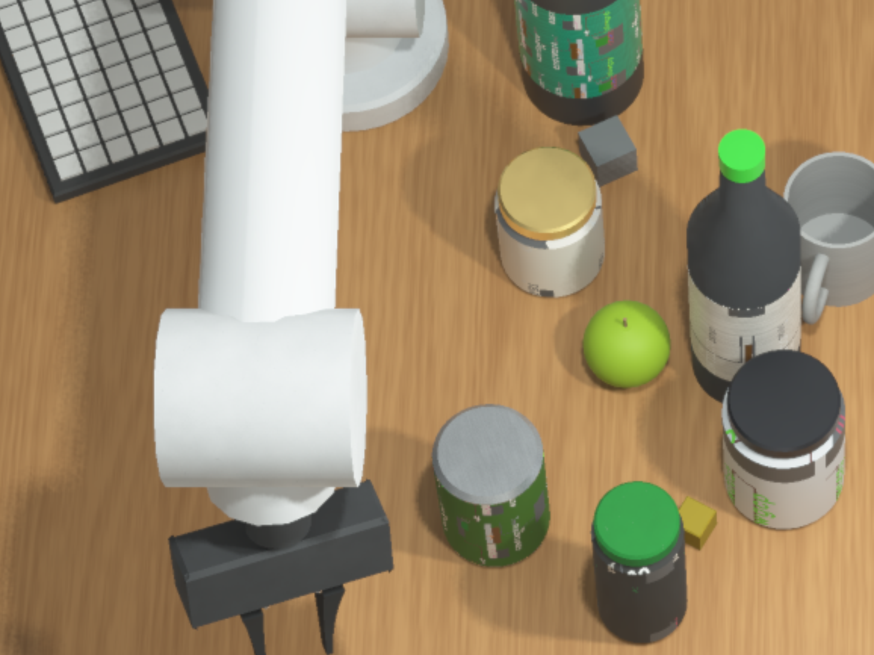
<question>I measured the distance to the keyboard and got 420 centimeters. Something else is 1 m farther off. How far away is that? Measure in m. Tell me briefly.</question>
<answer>Going by the figure you gave, it's 5.2 m.</answer>
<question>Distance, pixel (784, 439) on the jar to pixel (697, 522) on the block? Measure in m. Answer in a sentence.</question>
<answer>A straight line from pixel (784, 439) on the jar to pixel (697, 522) on the block would be 0.15 m long.</answer>
